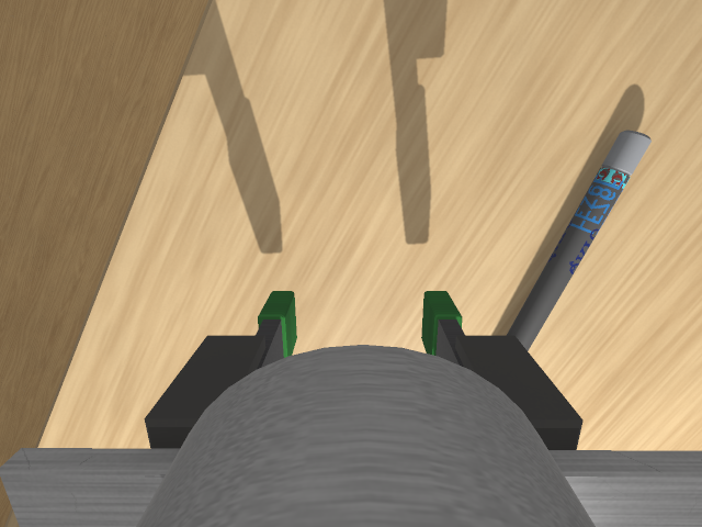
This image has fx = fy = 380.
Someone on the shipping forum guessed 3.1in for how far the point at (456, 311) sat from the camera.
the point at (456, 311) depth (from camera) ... 4.8in
